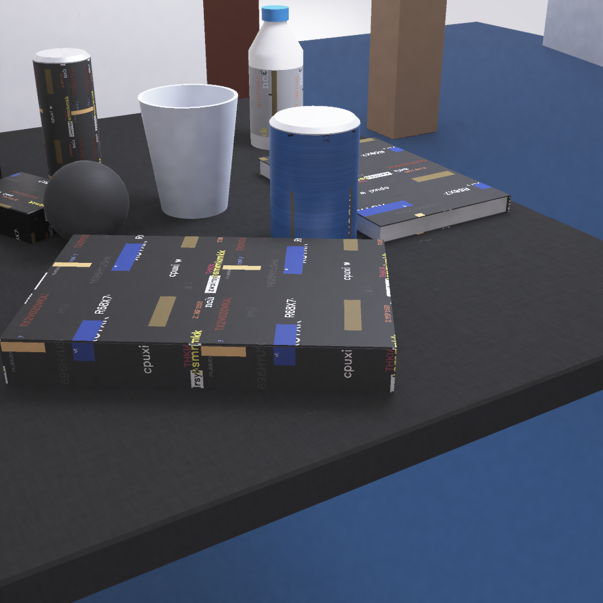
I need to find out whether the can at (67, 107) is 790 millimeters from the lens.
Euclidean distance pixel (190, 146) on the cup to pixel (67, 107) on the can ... 140 millimeters
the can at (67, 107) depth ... 799 millimeters
